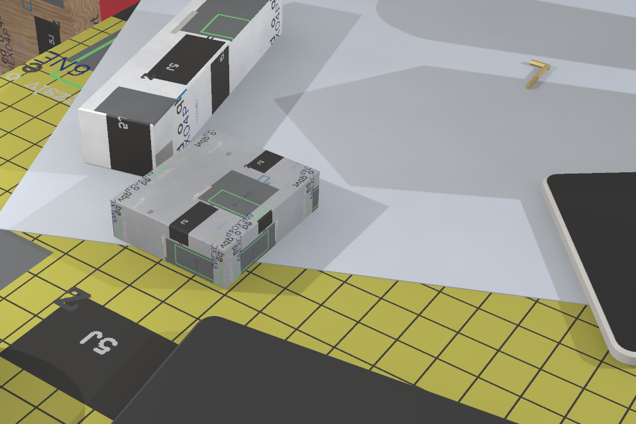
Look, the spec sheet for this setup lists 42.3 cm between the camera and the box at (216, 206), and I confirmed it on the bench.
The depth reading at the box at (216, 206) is 42.3 cm.
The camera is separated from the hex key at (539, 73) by 54.7 cm.
